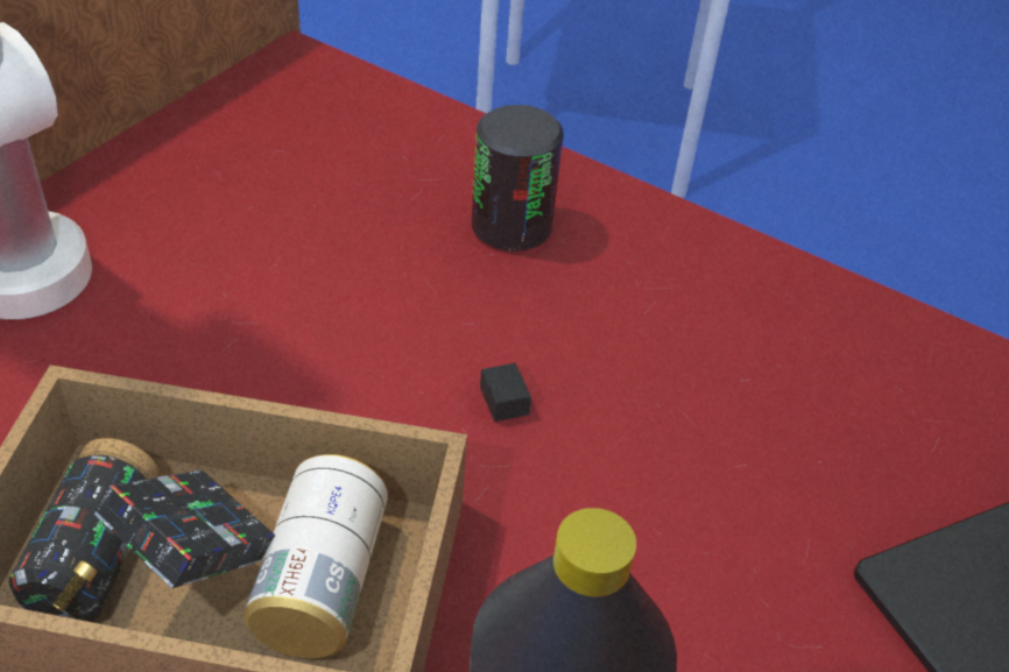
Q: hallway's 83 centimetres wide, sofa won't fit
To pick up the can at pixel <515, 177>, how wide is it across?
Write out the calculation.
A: Depth ≈ 98.6 cm
Edges: (474, 174), (557, 181)
Span in the image = sqrt((557 - 474)^2 + (181 - 174)^2) = 83 px
Focal length ≈ 1150 px
Actual span = depth * span in the image / focal length = 98.6 * 83 / 1150 = 7.1 cm
